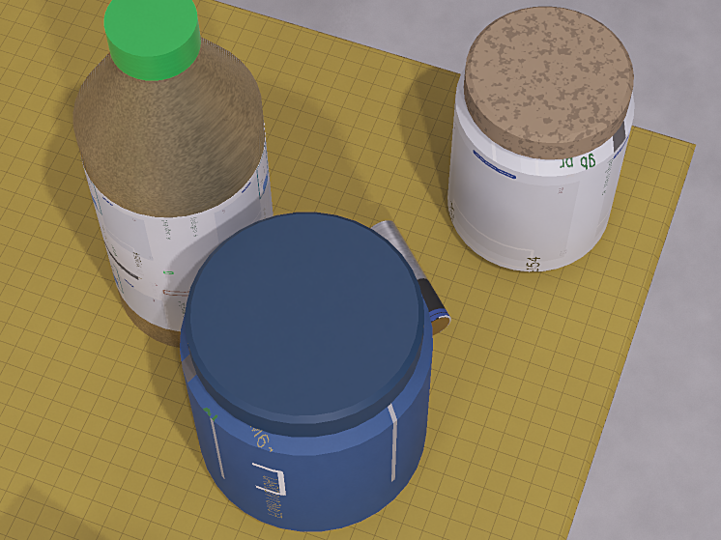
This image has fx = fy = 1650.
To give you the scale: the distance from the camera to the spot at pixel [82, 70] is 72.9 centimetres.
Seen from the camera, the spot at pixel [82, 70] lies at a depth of 72.9 centimetres.
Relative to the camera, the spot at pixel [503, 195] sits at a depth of 62.8 centimetres.
